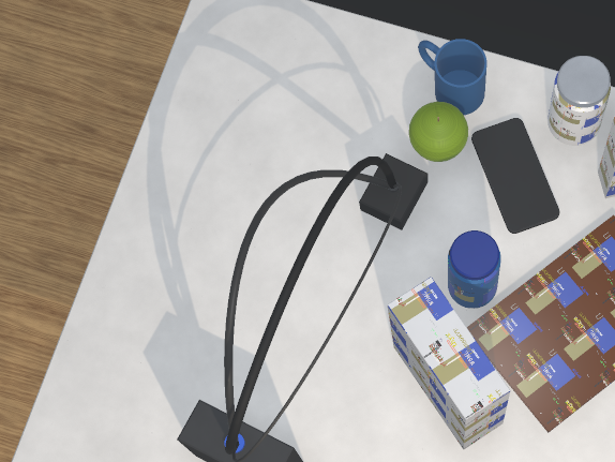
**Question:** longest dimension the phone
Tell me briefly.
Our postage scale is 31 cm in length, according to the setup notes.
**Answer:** The overall length of the phone works out to 15 cm.

